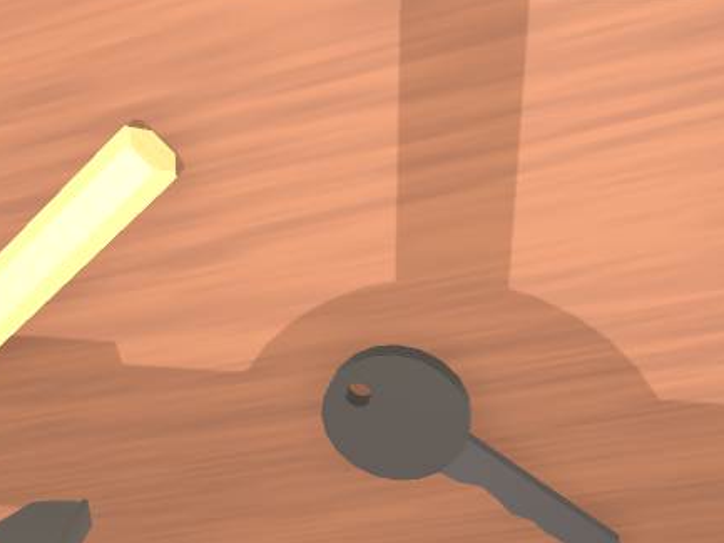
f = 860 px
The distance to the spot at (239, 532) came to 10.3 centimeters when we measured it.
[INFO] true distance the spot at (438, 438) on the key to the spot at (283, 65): 4.1 centimeters.
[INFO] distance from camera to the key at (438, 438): 8.9 centimeters.
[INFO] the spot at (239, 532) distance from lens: 10.3 centimeters.
